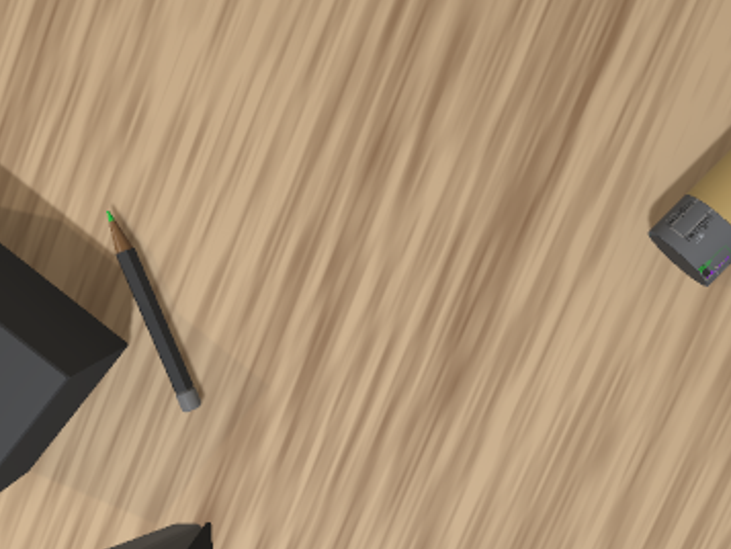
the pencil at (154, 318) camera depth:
0.345 m
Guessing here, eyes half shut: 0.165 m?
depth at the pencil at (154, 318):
0.345 m
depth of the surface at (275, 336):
0.351 m
